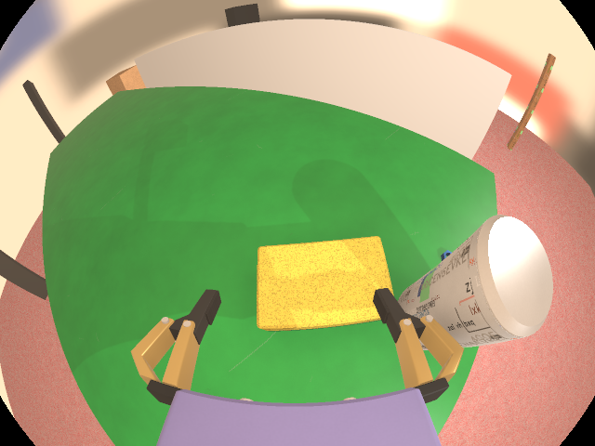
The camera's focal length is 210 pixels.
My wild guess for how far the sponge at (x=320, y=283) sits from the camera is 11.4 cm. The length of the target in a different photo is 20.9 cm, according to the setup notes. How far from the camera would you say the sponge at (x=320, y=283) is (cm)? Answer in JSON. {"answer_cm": 15.5}
